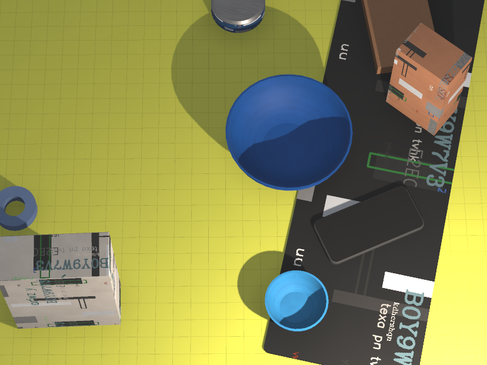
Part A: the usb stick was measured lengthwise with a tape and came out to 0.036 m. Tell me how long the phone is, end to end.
The true length of the phone, not its pixel size, is 0.15 m.
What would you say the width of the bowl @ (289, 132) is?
Measured across, the bowl @ (289, 132) comes to 0.18 m.
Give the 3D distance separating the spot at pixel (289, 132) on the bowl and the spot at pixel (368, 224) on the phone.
The Euclidean distance from the spot at pixel (289, 132) on the bowl to the spot at pixel (368, 224) on the phone measures 0.19 m.
